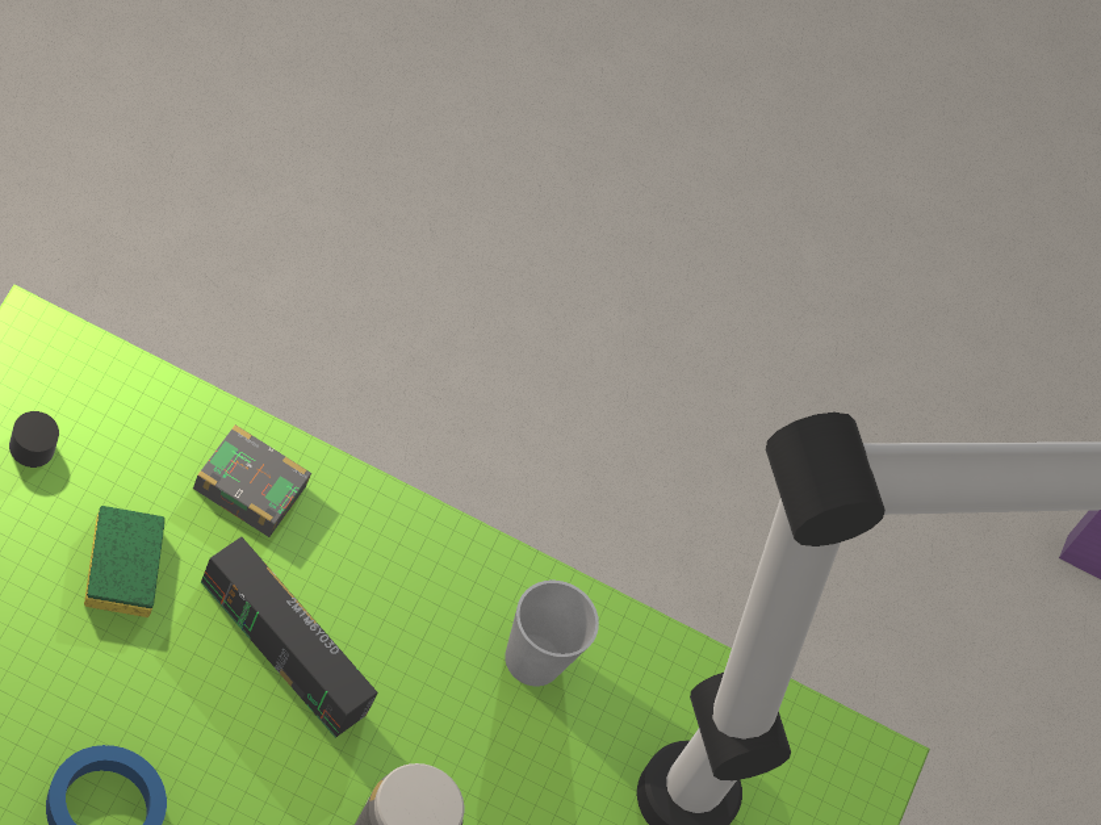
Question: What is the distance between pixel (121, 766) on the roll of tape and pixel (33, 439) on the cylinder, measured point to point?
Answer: 33 centimeters

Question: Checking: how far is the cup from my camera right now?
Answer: 333 centimeters

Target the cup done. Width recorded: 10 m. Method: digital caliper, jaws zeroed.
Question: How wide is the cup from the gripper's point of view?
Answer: About 10 centimeters, going by the photo. Is 10 m a typo?

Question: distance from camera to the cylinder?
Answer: 328 centimeters

